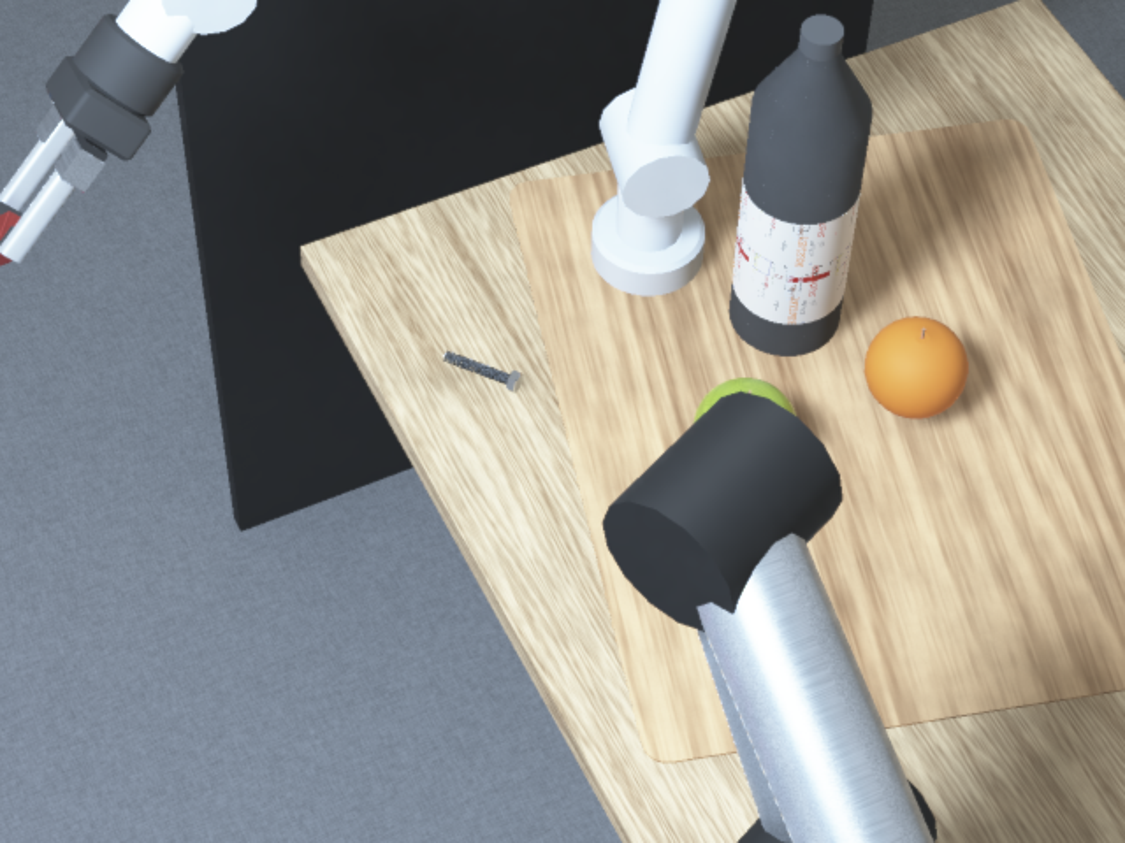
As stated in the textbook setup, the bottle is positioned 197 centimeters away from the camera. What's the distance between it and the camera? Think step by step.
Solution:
Distance = 197.0 cm, as given
No estimate is needed, so the answer is 197.0 cm.
